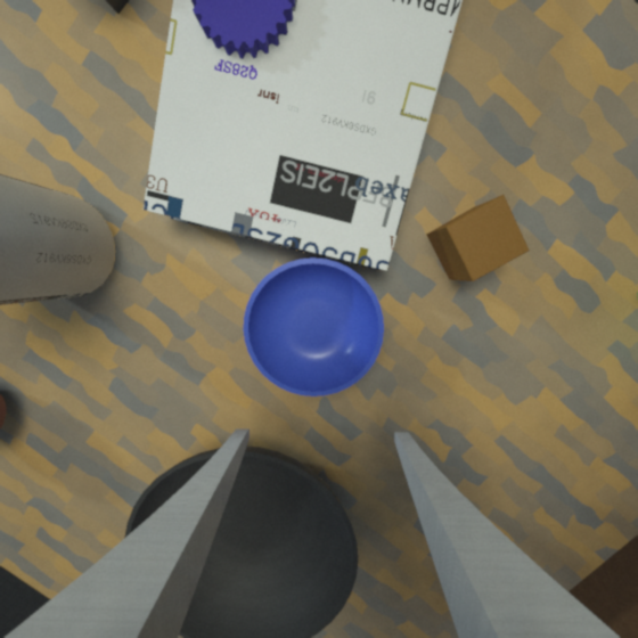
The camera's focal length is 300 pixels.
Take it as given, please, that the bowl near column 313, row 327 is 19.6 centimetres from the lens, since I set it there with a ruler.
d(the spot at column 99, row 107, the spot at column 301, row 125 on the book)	12.8 centimetres.
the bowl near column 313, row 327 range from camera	19.6 centimetres.
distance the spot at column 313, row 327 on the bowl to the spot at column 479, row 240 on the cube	10.5 centimetres.
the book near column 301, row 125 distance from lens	15.4 centimetres.
